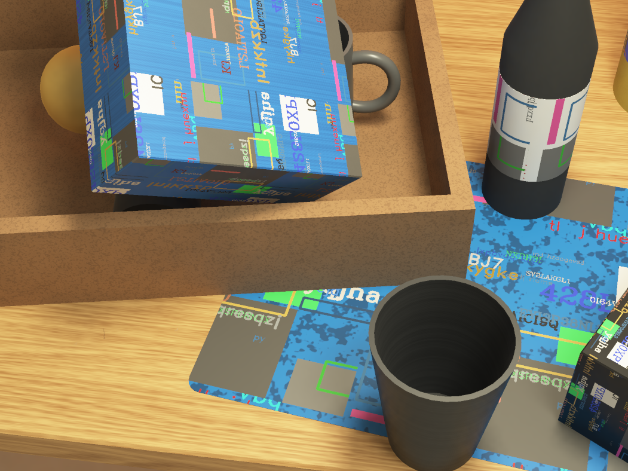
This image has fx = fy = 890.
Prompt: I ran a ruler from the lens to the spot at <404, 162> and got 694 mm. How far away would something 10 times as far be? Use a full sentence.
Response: That comes to 6940 mm.

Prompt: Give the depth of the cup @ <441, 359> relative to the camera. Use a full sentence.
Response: The camera sees the cup @ <441, 359> at a depth of 536 mm.

